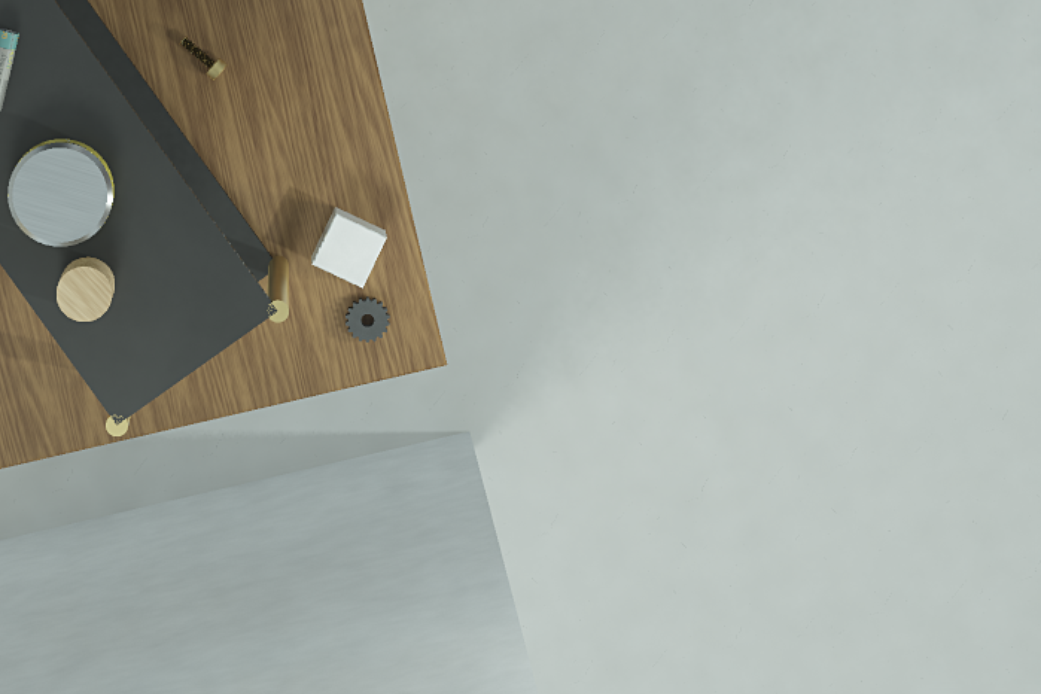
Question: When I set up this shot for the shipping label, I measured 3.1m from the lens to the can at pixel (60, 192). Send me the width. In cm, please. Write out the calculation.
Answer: Distance ≈ 310.0 cm, as given
Opposite edges: (23, 230), (98, 155)
Size in pixels = √((98 − 23)² + (230 − 155)²) = 106 px
Focal length ≈ 3890 px
True size = distance × size in pixels ÷ focal length = 310.0 × 106 ÷ 3890 = 8.4 cm
